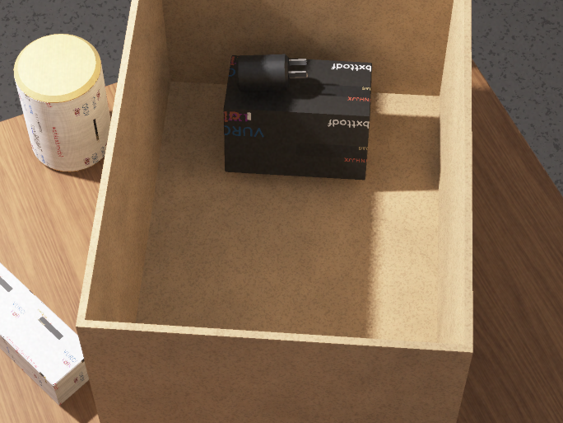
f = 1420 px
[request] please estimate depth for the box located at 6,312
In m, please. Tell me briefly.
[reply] Estimated at 1.15 metres.
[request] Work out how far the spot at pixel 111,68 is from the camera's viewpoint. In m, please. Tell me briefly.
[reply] About 2.22 metres.
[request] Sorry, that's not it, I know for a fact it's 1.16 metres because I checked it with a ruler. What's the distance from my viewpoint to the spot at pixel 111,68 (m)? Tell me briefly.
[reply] The depth is 1.16 metres.
